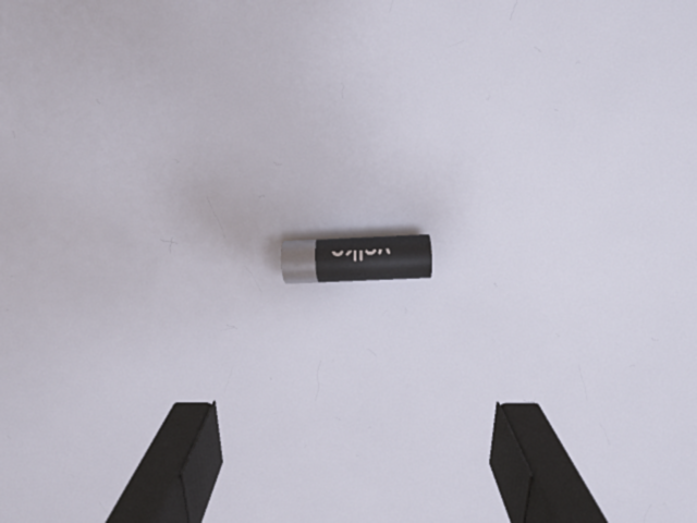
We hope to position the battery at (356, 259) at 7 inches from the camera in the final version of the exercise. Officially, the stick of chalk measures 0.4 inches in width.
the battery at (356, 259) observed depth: 8.4 inches.
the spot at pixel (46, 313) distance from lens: 10 inches.
